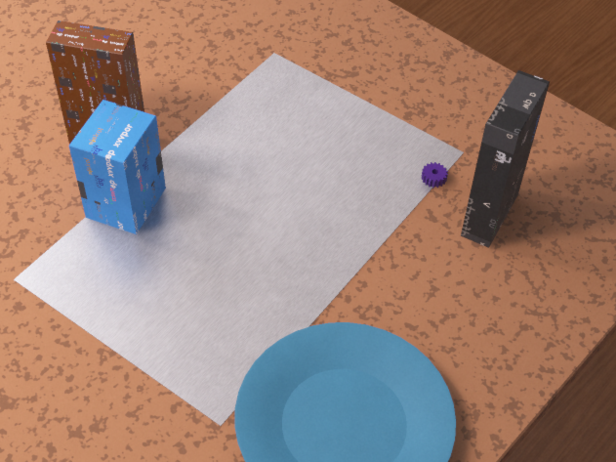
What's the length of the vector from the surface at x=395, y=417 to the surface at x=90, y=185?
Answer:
41.2 centimetres.
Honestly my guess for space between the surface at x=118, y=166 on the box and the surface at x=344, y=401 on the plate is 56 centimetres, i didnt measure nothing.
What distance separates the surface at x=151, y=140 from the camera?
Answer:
111.3 centimetres.
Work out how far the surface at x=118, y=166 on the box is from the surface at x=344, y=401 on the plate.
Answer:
33.6 centimetres.
